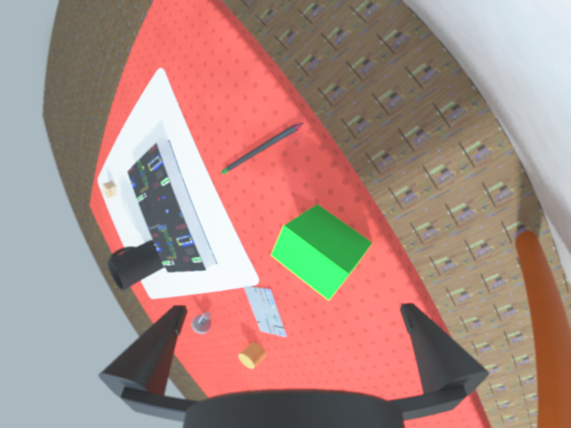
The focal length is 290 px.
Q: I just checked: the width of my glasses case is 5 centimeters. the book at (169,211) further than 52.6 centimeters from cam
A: nope
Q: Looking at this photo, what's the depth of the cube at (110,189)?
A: ~57.3 centimeters
